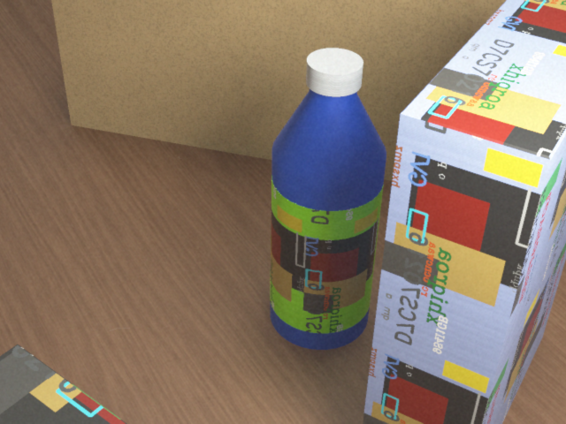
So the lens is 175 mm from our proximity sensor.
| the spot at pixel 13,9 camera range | 920 mm. |
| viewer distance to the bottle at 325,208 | 465 mm. |
